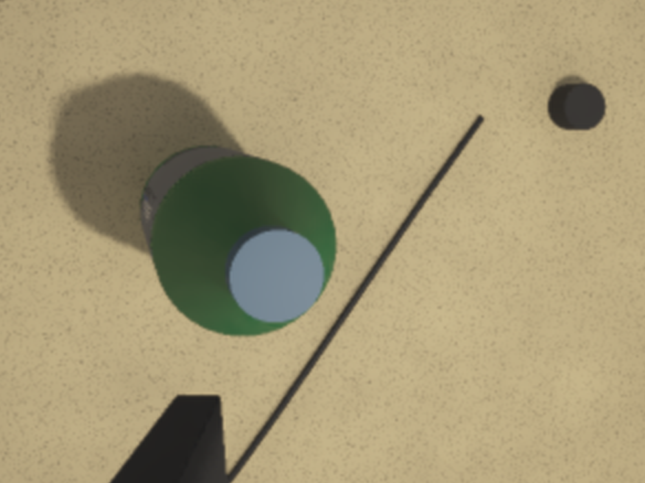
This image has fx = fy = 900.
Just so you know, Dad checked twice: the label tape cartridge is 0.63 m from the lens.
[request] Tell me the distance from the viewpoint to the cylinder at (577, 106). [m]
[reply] approx. 0.516m
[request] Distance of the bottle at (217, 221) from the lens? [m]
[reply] approx. 0.325m
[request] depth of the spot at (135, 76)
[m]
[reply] approx. 0.485m
